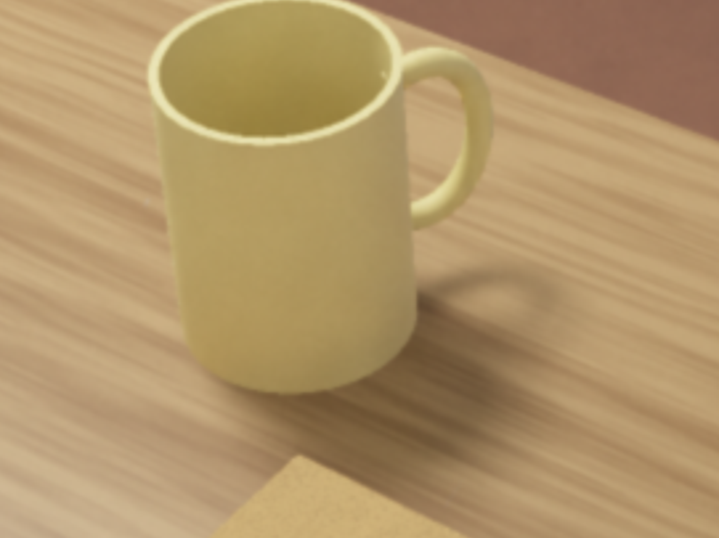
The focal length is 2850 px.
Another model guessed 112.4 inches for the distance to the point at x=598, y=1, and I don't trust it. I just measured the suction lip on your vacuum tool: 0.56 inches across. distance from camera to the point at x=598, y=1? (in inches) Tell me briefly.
The camera is 94 inches from the point at x=598, y=1.
